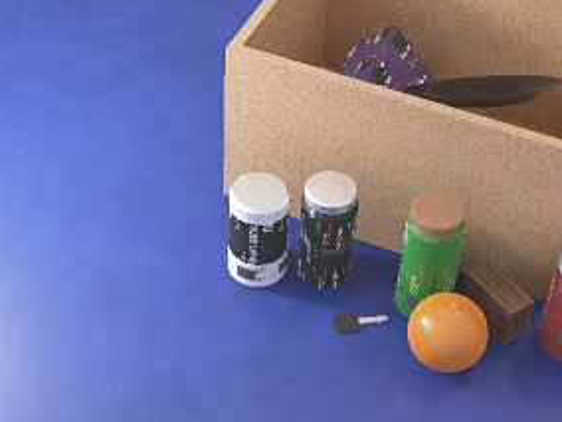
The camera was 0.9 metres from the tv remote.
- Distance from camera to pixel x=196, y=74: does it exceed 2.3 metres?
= No.
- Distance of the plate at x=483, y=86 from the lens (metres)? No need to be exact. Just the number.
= 1.5
